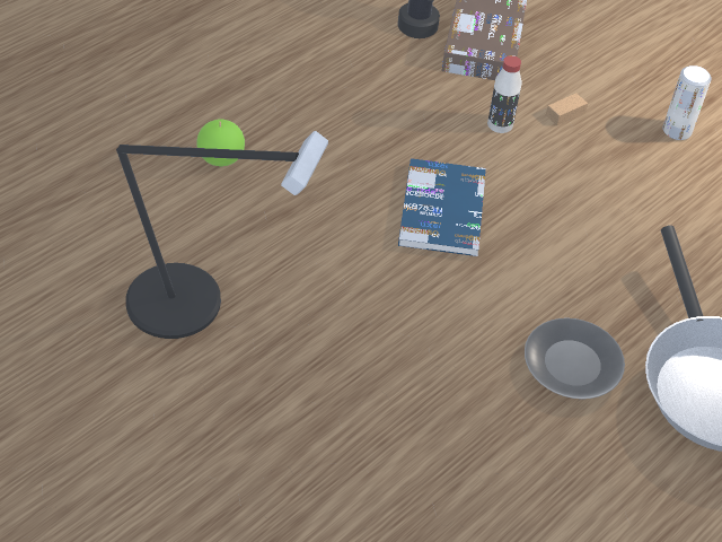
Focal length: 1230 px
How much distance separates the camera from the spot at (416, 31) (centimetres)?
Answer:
233 centimeters.
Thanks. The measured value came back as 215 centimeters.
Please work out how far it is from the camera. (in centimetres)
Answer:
215 centimeters.
